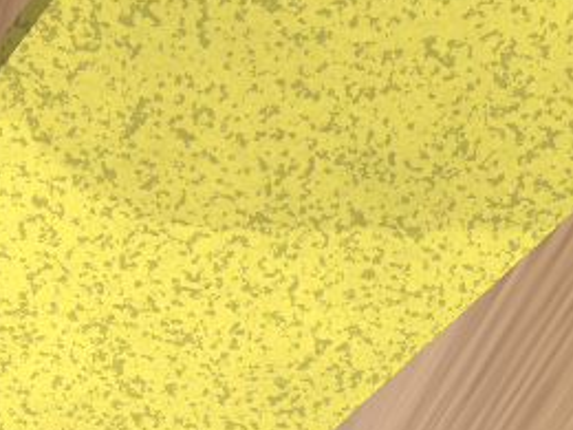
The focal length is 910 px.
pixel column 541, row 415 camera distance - 16.8 cm
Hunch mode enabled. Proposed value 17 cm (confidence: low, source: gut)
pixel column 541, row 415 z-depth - 16.8 cm
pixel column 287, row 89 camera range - 9.9 cm
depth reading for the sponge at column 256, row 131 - 10.1 cm
